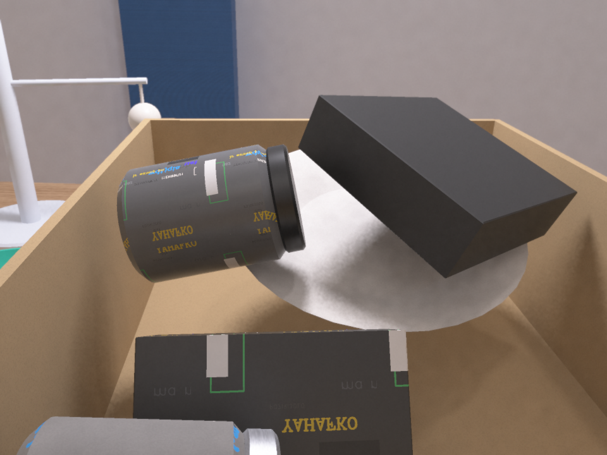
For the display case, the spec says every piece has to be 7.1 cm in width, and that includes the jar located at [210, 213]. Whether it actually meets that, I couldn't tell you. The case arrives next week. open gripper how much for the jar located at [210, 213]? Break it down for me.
Distance from the camera ≈ 36.1 cm
Opposite edges: (197, 156), (219, 270)
Apparent span = √((219 - 197)² + (270 - 156)²) = 116 px
Focal length ≈ 520 px
Real span = distance from the camera × apparent span / focal length = 36.1 × 116 / 520 = 8.1 cm
